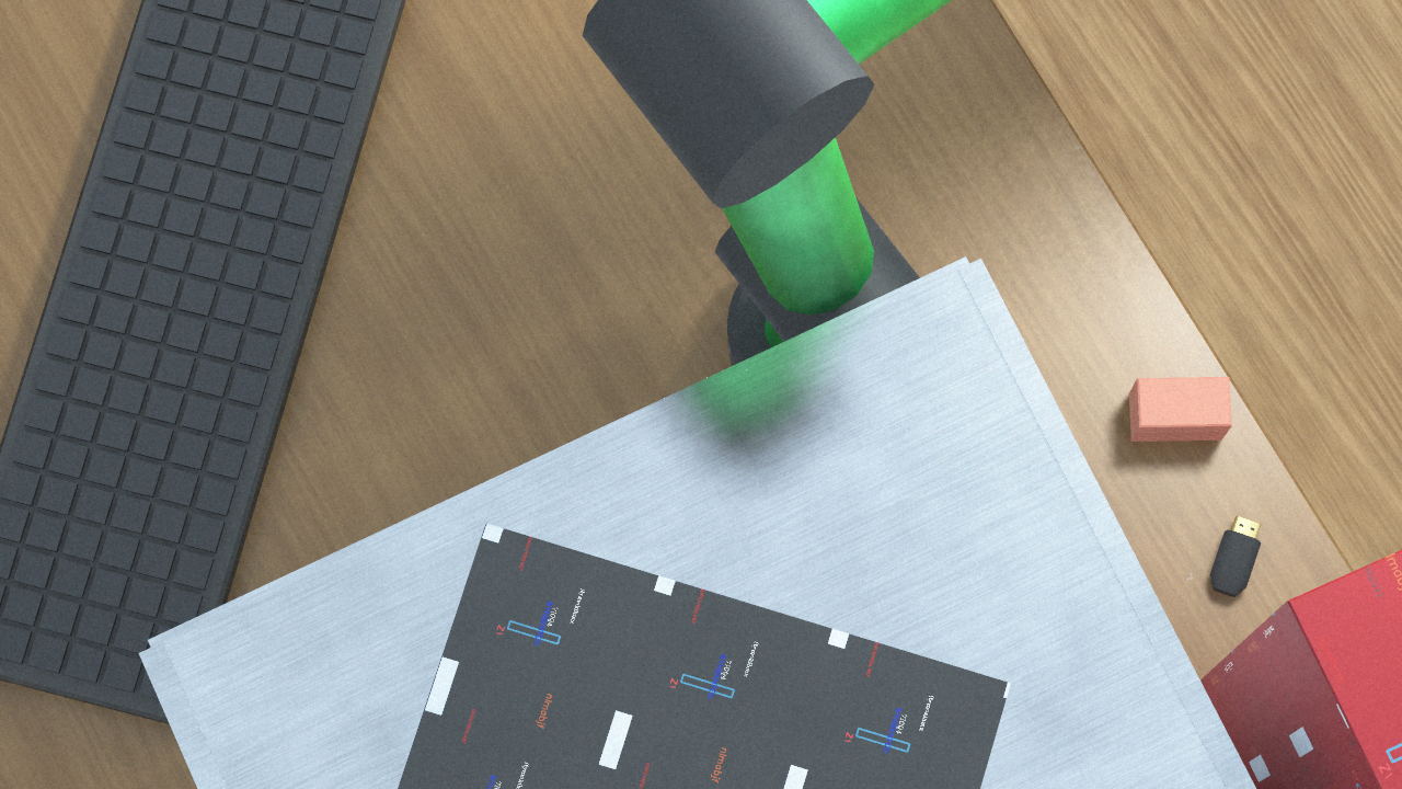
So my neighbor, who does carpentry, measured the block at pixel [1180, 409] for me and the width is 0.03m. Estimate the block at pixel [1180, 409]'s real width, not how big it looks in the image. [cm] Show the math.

Real size ≈ 3.0 cm, as given
So the width is 3.0 cm.
